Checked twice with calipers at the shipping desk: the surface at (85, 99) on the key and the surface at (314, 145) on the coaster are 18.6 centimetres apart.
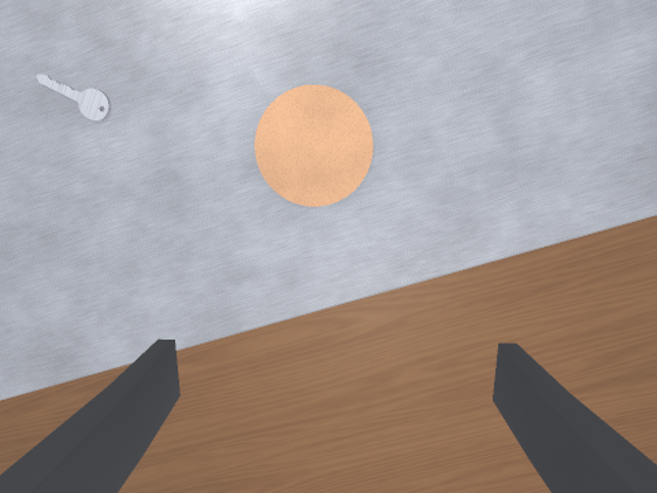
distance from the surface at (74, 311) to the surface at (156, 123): 18.9 centimetres.
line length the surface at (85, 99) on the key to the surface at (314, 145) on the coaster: 18.6 centimetres.
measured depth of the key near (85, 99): 33 centimetres.
